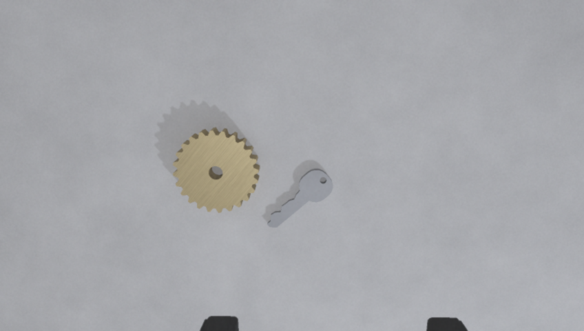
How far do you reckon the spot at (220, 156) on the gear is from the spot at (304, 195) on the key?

The Euclidean distance from the spot at (220, 156) on the gear to the spot at (304, 195) on the key measures 5.3 cm.

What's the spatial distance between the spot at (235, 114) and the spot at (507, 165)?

The straight-line distance between the spot at (235, 114) and the spot at (507, 165) is 15.9 cm.

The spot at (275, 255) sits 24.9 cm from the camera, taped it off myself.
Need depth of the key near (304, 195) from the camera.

The key near (304, 195) has a depth from the camera of 23.4 cm.

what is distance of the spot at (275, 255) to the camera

The depth of the spot at (275, 255) is 24.9 cm.

